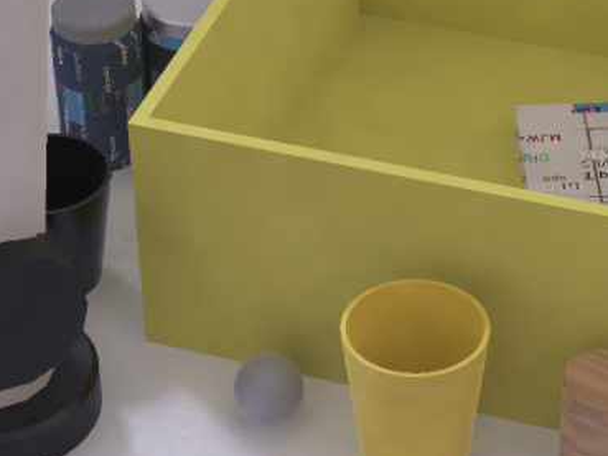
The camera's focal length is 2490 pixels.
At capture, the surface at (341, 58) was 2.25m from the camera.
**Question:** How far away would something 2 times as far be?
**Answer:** It works out to 4.5m.

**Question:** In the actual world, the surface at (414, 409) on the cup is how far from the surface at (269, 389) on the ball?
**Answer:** Going straight from the surface at (414, 409) on the cup to the surface at (269, 389) on the ball covers 0.15m.

